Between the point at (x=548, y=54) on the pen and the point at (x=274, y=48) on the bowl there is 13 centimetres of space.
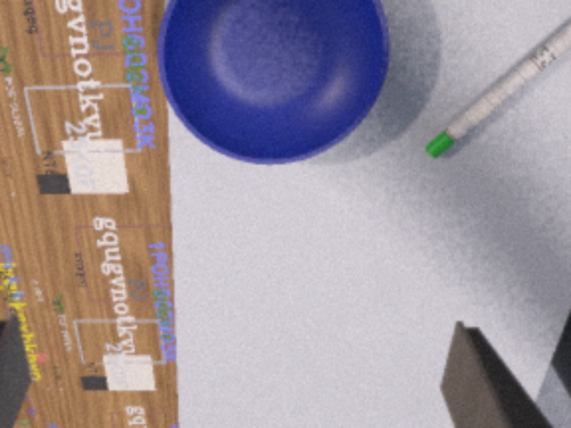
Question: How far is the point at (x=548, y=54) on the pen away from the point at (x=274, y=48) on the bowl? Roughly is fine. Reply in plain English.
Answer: It's 13 centimetres, as stated.

